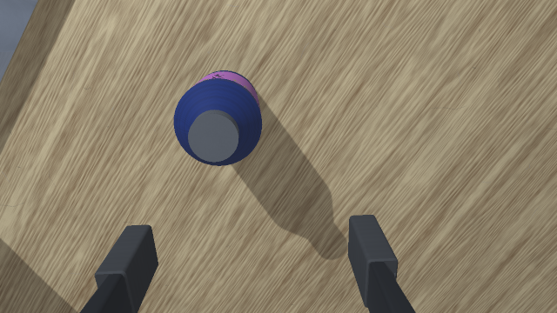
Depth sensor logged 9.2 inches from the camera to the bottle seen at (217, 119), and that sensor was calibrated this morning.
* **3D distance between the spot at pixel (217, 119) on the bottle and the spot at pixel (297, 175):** 7 inches
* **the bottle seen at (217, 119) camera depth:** 9.2 inches
